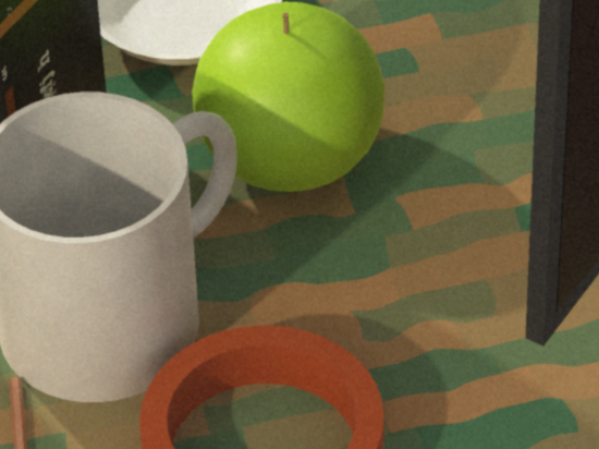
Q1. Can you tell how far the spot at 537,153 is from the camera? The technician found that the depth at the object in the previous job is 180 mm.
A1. 1126 mm

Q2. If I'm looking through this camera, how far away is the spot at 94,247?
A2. 1228 mm

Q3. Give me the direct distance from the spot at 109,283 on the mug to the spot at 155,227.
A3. 30 mm

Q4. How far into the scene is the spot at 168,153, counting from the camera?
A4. 1279 mm

